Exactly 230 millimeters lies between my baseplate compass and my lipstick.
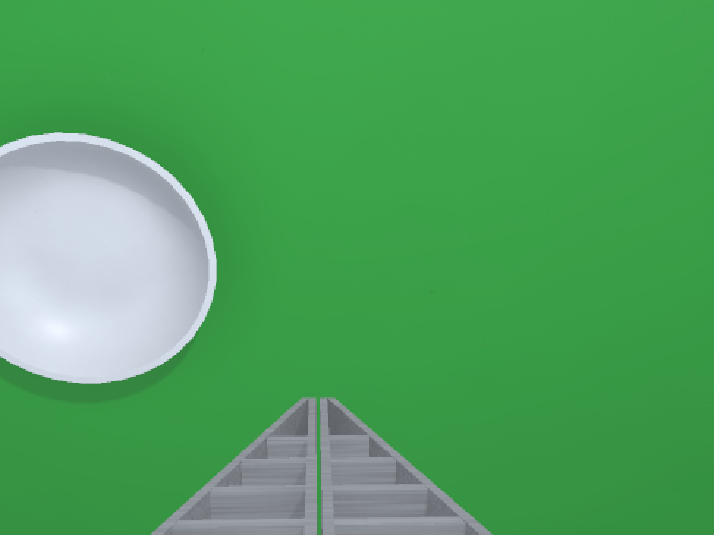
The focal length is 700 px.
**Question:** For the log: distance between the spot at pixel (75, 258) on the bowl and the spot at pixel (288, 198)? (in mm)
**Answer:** 95 millimeters

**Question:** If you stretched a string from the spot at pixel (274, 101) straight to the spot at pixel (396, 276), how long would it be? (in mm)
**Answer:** 96 millimeters

